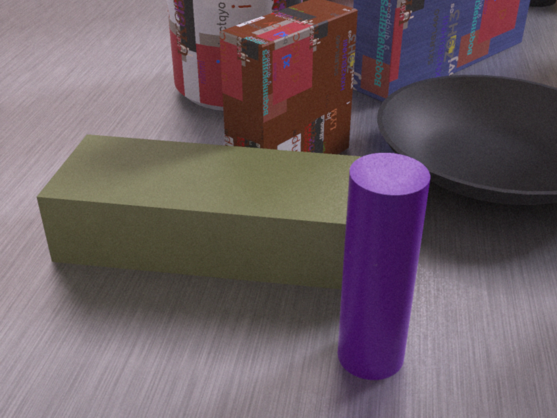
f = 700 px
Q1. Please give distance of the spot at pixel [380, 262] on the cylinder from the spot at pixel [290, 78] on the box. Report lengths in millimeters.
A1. 143

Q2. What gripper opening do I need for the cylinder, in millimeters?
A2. 26

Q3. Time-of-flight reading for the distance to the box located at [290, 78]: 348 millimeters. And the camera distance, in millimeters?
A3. 348

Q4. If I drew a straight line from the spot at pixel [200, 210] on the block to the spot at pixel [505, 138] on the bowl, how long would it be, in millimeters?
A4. 215

